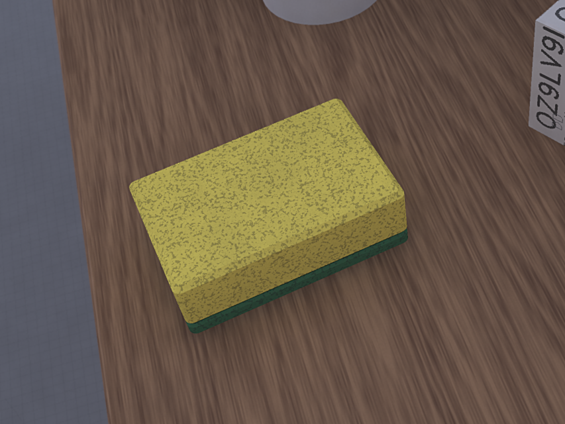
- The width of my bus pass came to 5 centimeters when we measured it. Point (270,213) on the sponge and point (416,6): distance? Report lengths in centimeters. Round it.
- Point (270,213) on the sponge and point (416,6) are 15 centimeters apart.
